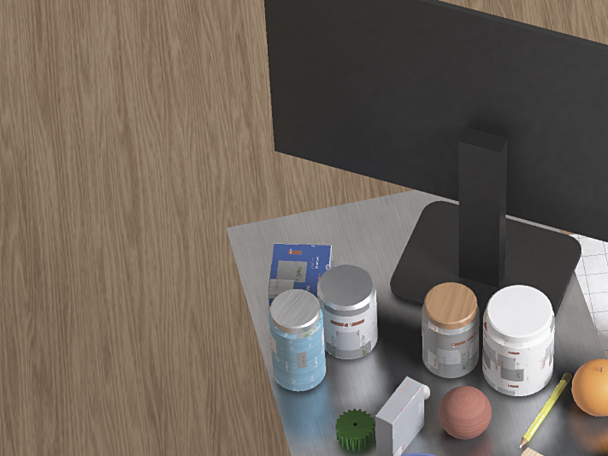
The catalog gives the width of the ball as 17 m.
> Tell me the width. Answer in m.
17 m can't be right. It looks like about 0.06 m.
